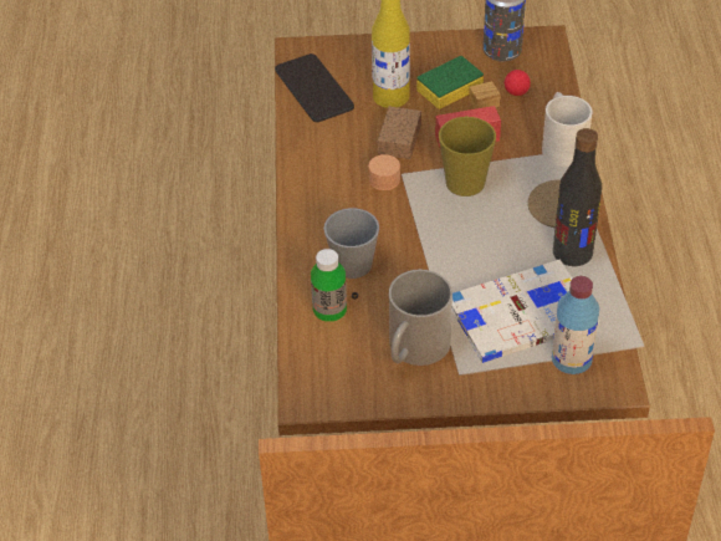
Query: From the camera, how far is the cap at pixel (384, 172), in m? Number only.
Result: 2.29
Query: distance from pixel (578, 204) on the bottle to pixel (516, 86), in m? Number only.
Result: 0.39
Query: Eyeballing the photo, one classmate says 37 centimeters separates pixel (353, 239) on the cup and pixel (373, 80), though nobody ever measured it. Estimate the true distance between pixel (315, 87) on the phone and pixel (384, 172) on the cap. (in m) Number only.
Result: 0.26
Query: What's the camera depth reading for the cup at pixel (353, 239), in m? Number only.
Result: 2.2
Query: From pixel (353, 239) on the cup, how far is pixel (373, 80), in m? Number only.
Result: 0.34
